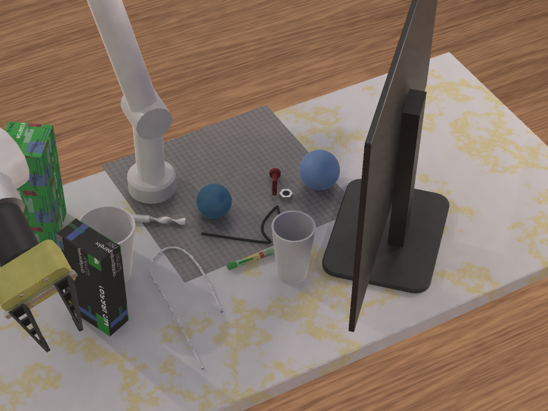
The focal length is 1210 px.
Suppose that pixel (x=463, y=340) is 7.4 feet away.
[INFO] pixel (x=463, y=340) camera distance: 7.4 feet
